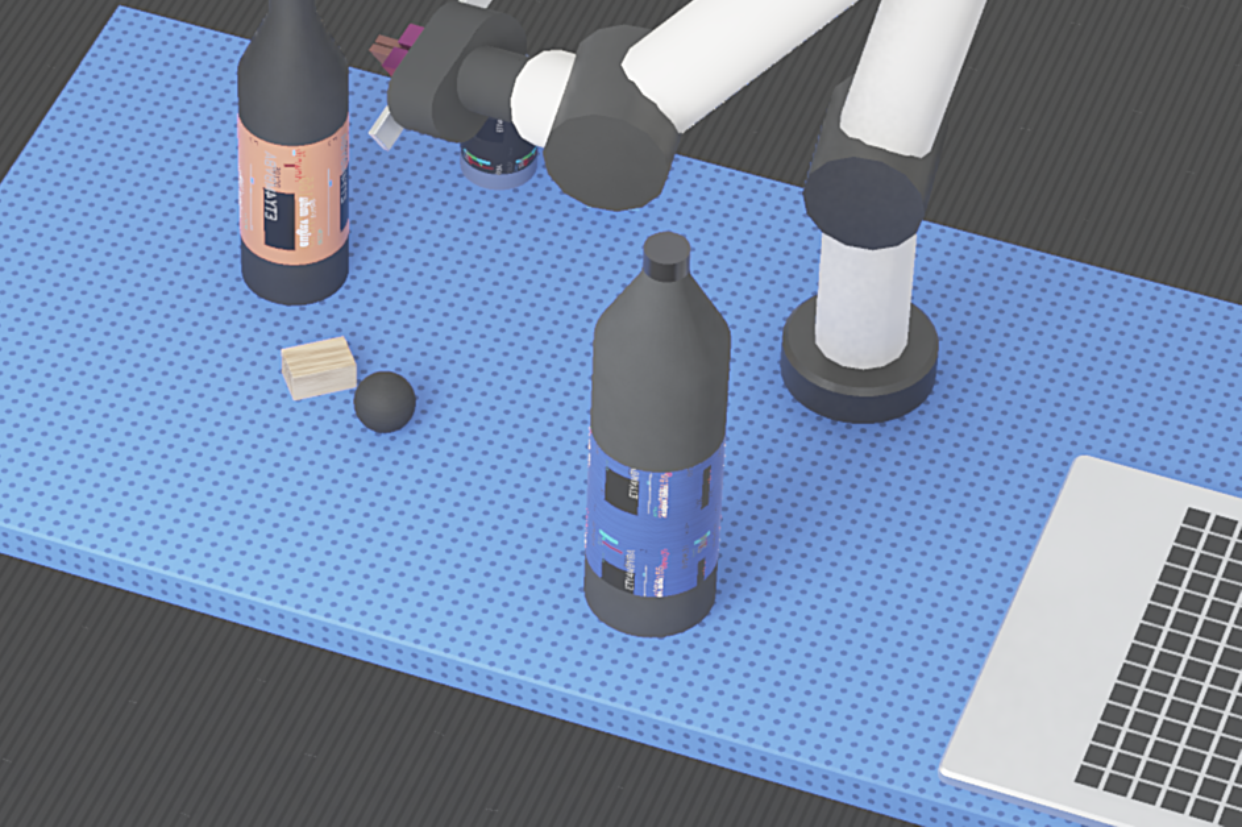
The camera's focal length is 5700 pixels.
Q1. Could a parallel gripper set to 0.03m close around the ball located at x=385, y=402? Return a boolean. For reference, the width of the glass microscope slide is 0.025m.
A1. false

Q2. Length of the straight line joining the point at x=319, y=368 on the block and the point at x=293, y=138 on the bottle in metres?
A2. 0.16

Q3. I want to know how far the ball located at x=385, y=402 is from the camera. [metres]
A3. 3.85

